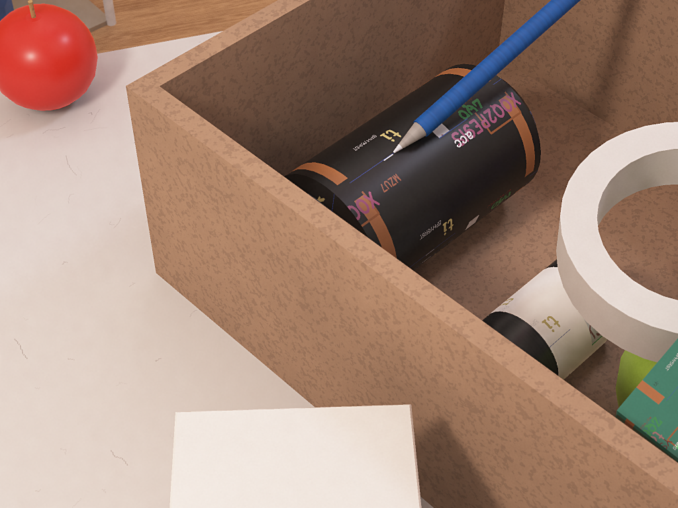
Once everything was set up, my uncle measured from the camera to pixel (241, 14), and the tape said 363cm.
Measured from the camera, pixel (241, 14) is 363cm away.
